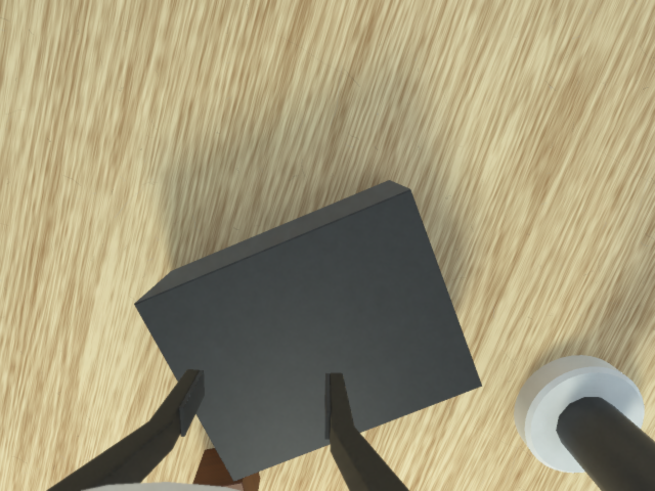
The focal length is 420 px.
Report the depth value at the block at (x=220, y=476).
approximately 29.2 cm
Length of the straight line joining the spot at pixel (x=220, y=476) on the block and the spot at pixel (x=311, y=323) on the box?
approximately 14.7 cm
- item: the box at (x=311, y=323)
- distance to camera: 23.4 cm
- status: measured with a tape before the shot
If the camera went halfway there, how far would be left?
11.7 cm
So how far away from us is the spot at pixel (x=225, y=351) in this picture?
approximately 23.6 cm
